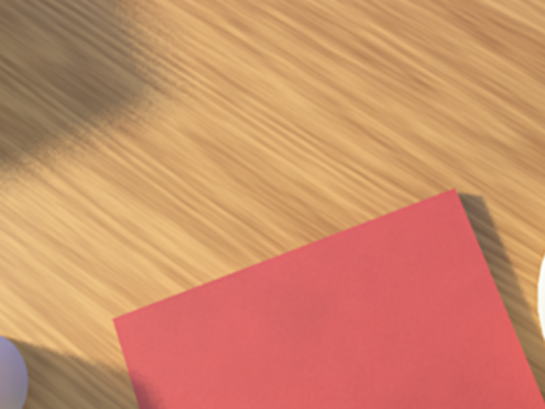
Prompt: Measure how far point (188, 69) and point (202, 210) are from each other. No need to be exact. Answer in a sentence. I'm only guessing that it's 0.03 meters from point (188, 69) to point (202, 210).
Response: My estimate is 0.04 meters.

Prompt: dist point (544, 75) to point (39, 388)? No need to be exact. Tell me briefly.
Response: Just about 0.15 meters.

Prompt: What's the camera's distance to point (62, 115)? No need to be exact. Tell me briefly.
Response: Around 0.21 meters.

